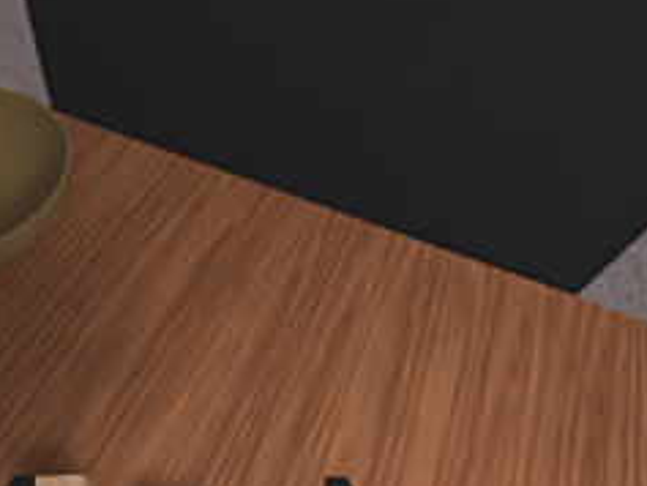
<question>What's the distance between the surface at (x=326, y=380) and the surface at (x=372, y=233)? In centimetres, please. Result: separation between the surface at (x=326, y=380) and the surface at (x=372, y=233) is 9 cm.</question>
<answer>9 cm</answer>
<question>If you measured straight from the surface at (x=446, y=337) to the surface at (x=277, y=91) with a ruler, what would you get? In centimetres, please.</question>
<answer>about 30 cm</answer>
